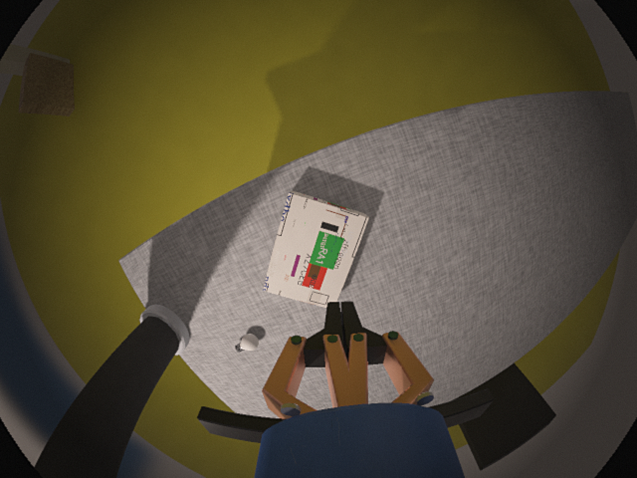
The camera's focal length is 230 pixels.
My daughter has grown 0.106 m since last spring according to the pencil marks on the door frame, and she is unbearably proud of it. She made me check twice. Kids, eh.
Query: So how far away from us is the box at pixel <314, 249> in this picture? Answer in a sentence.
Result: Along the camera's viewing axis, the box at pixel <314, 249> is 0.23 m out.
